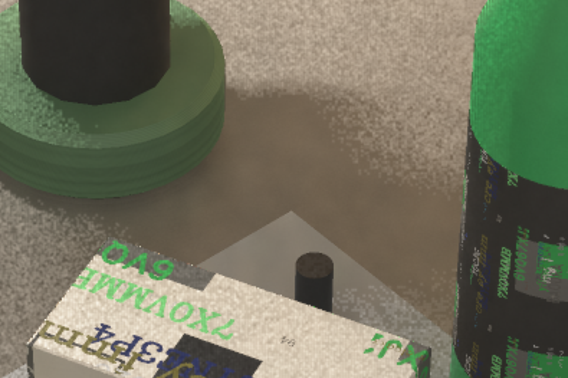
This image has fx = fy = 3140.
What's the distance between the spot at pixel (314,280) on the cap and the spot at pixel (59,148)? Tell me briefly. Roughly 12.4 cm.
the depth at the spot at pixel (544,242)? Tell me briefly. Around 108.9 cm.
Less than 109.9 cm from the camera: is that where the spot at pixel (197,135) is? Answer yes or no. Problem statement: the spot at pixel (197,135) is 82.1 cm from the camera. Yes.
